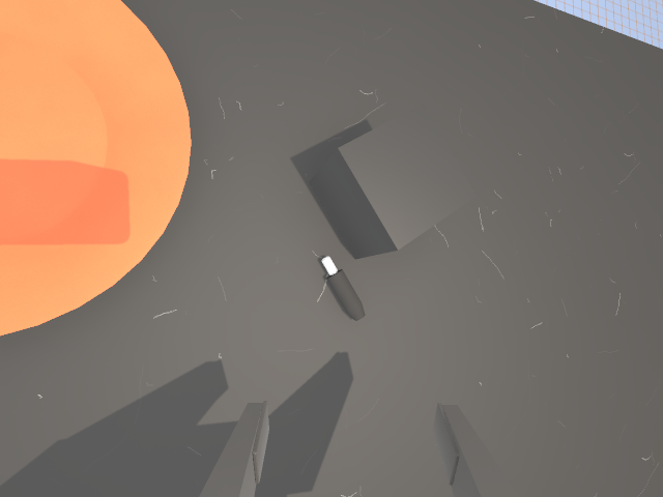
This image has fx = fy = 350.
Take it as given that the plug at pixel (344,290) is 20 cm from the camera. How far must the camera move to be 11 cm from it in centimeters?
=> 9 cm
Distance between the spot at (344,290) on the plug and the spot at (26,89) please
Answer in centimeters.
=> ~18.5 cm
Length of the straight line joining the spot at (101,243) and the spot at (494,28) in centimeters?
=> ~30.4 cm
